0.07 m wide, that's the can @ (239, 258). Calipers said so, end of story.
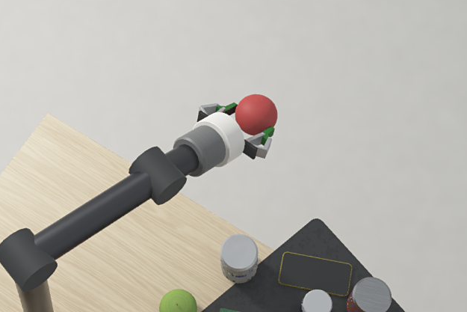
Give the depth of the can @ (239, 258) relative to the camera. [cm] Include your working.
True span = 7.0 cm (your figure)
Edges: (220, 258), (257, 258)
Span in pixels = 257 - 220 = 37 px
Focal length: about 880 px
Distance = focal length * true span / span in pixels = 880 * 7.0 / 37 = 166.5 cm
